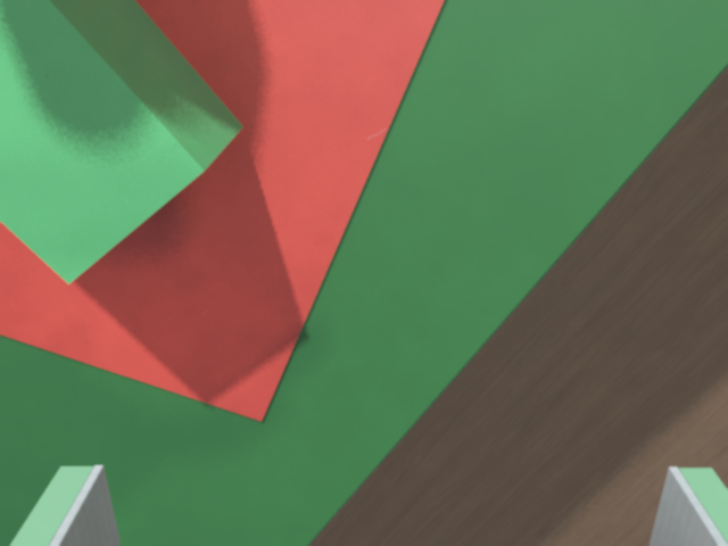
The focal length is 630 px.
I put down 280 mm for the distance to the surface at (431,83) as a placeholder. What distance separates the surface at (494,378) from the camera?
996 mm

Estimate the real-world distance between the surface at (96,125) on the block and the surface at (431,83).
116 mm

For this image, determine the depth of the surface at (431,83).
227 mm

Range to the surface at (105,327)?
266 mm

